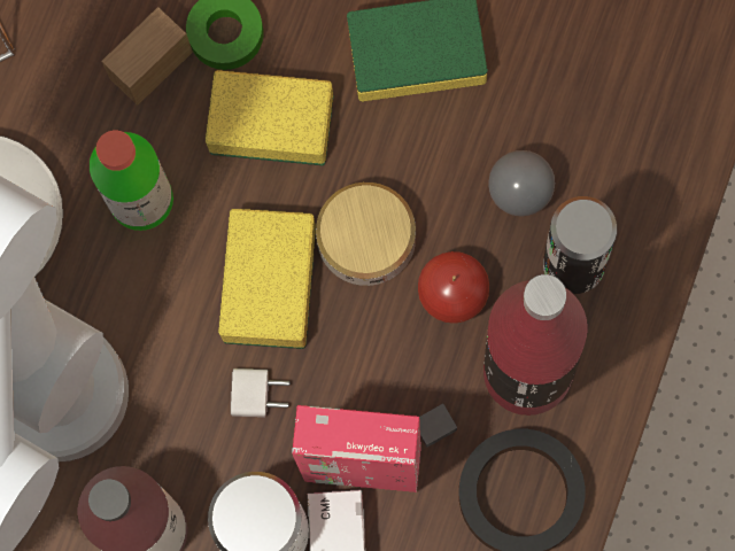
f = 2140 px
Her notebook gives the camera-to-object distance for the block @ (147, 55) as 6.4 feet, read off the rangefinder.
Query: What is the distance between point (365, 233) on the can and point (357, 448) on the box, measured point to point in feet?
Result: 0.8 feet
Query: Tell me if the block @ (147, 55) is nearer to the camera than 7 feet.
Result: Yes
